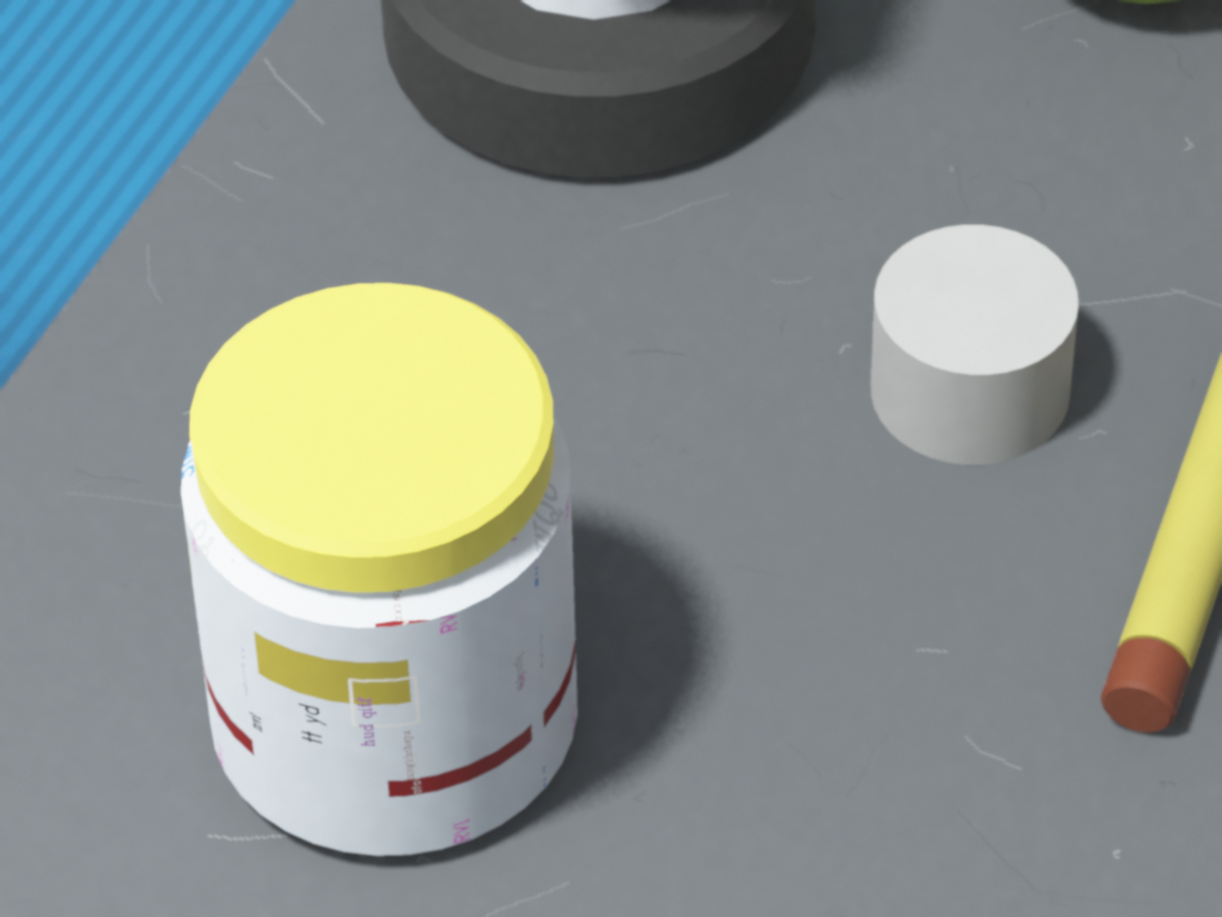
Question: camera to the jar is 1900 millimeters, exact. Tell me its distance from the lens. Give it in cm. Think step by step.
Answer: Depth ≈ 190.0 cm (as stated)
So the depth is 190.0 cm.
